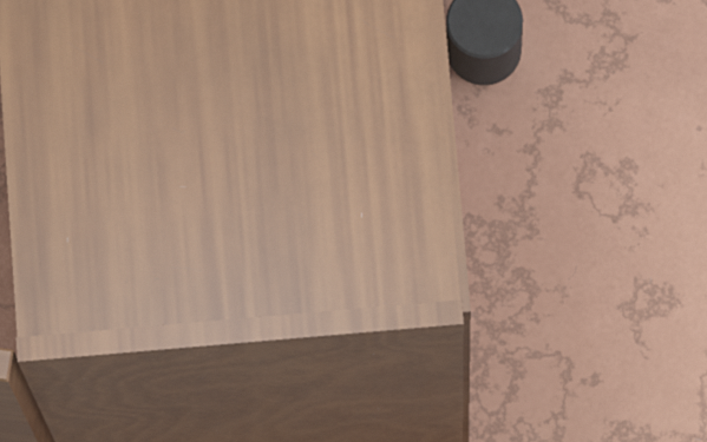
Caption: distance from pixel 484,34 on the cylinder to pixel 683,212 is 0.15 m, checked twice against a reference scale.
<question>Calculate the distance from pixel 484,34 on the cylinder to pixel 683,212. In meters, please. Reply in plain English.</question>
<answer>0.15 m, going by the figure you gave.</answer>
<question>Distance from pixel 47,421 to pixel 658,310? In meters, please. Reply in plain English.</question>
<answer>Straight line: 0.48 m.</answer>
